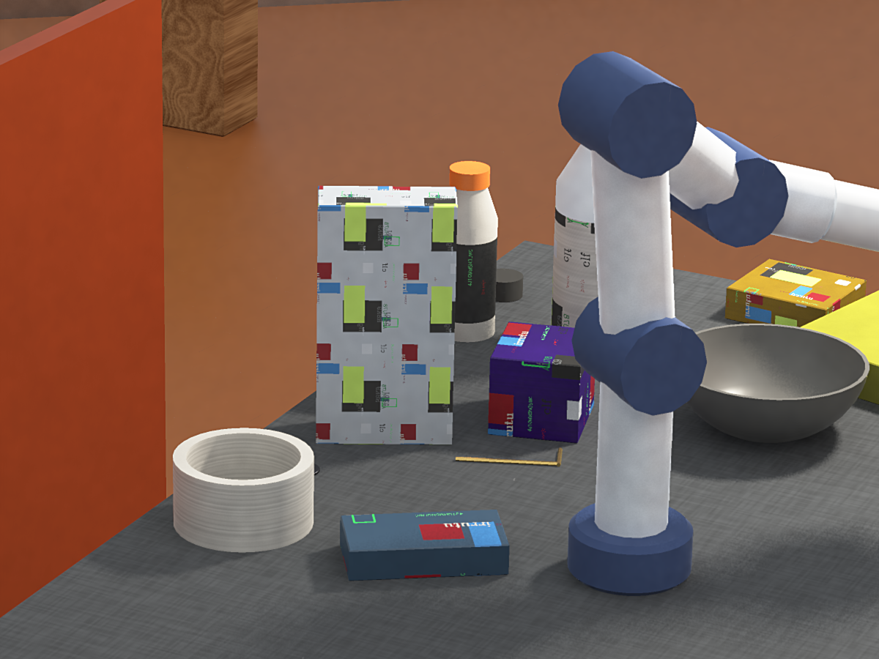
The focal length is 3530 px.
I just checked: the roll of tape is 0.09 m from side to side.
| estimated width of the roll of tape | 0.09 m |
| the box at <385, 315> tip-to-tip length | 0.18 m |
